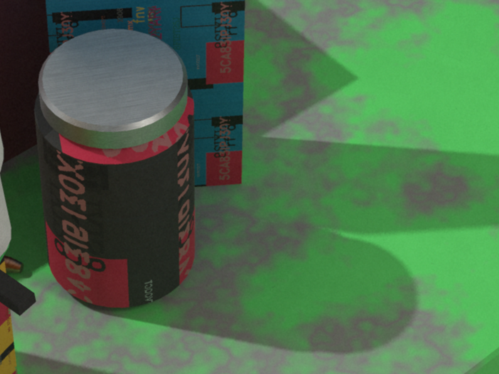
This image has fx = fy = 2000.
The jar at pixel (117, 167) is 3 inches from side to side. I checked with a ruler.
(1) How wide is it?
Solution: 3 inches.
